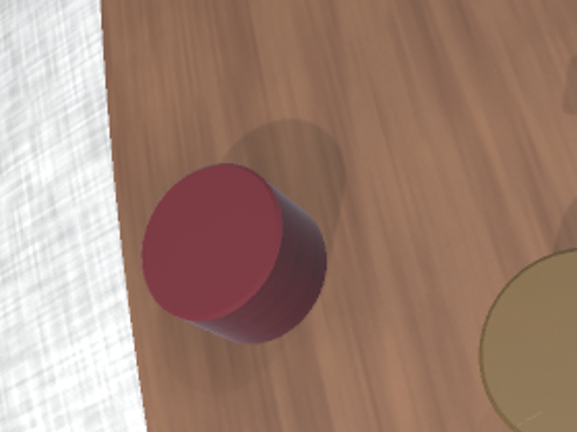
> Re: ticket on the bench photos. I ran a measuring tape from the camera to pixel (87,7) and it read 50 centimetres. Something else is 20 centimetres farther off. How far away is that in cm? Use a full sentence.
That would be 70 centimetres.
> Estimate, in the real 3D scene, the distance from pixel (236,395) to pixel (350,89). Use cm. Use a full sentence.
Measured in 3D, the distance from pixel (236,395) to pixel (350,89) is 14.2 centimetres.
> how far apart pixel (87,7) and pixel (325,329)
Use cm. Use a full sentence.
Pixel (87,7) and pixel (325,329) are 25 centimetres apart.
